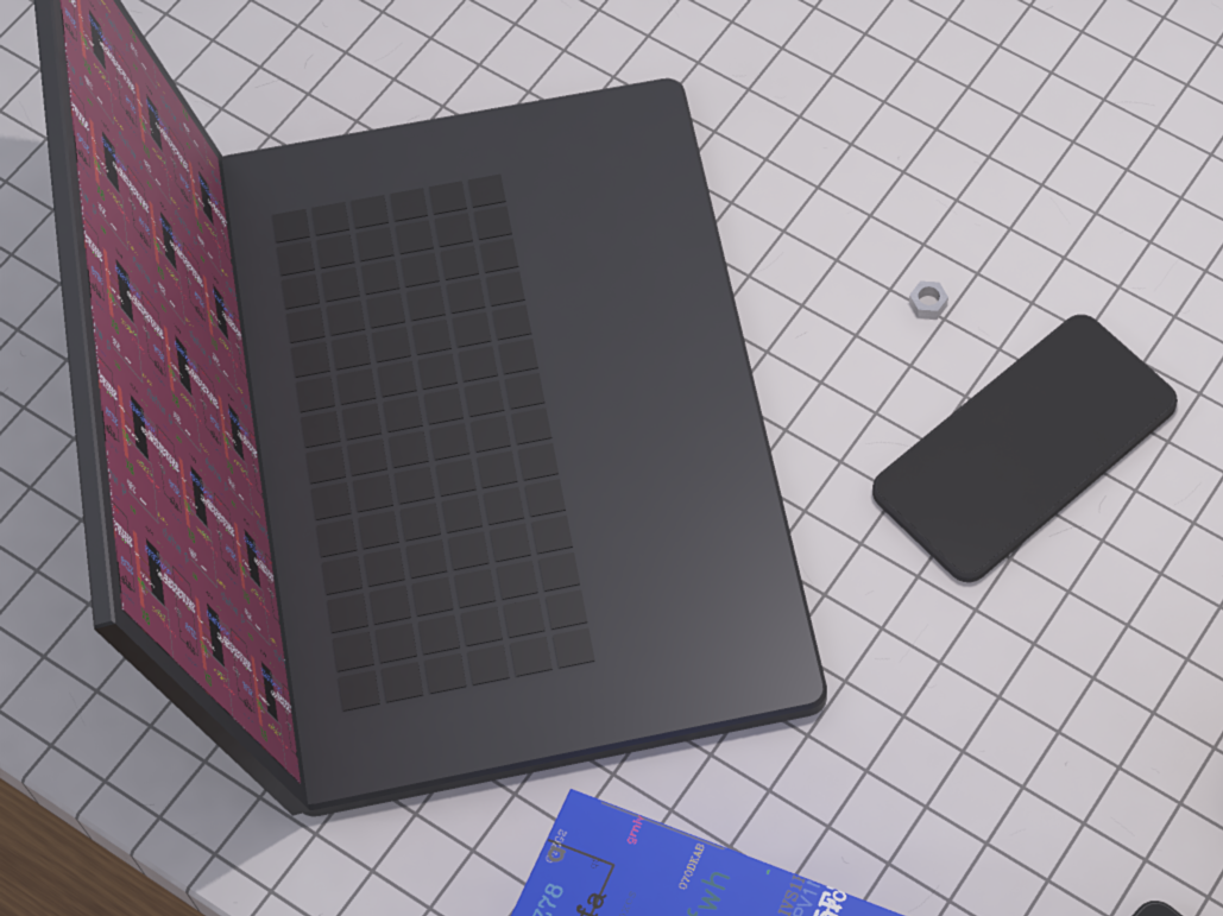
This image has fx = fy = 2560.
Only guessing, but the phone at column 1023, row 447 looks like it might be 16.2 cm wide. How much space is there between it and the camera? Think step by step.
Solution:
Physical span ≈ 6.8 cm
Edges: (979, 392), (1071, 500)
Span in pixels = √((1071 − 979)² + (500 − 392)²) = 142 px
Distance = focal length × physical span ÷ span in pixels = 2560 × 6.8 ÷ 142 = 122.6 cm
